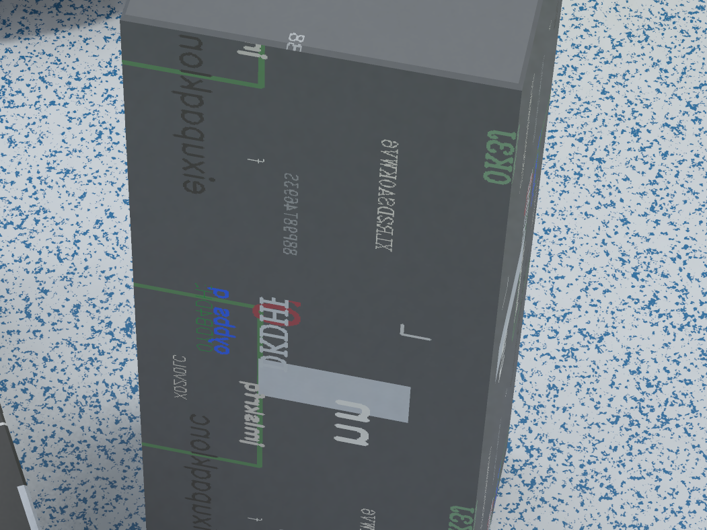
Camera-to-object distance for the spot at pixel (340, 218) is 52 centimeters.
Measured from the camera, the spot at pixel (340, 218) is 52 centimeters away.
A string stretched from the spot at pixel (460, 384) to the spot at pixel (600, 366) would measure 15 centimeters.
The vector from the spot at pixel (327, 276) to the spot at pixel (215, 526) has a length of 9 centimeters.
